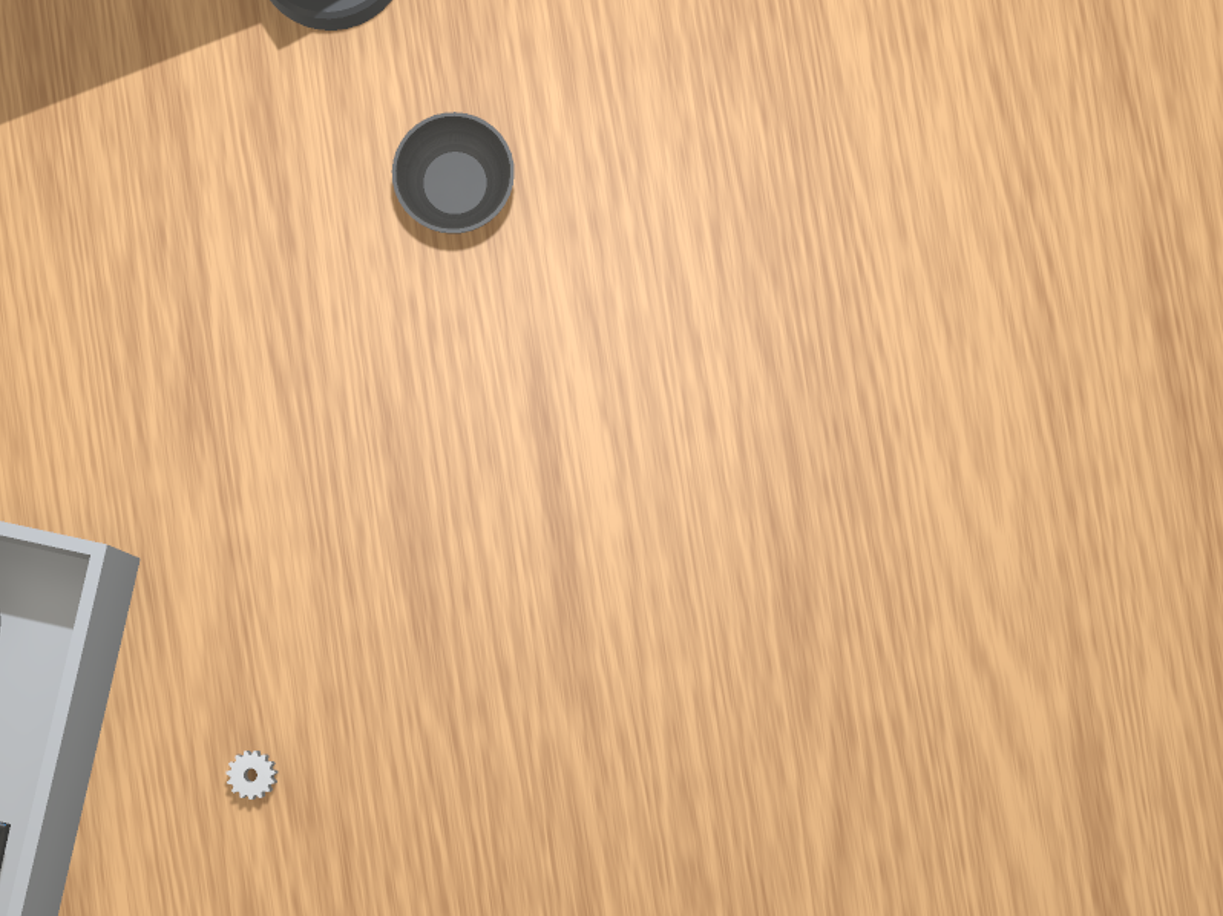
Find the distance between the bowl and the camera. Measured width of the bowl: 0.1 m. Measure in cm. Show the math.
Real size ≈ 10.0 cm, as given
Edge pixels: (410, 130), (496, 215)
Apparent size = √((496 − 410)² + (215 − 130)²) = 121 px
Focal length ≈ 2110 px
Distance = focal length × real size ÷ apparent size = 2110 × 10.0 ÷ 121 = 174.4 cm
